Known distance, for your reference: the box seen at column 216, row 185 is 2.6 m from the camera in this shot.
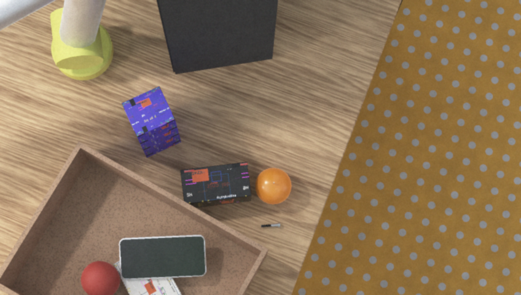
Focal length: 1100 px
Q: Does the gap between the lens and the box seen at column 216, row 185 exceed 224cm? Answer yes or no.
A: yes
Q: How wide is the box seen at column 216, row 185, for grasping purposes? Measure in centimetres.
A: roughly 9cm
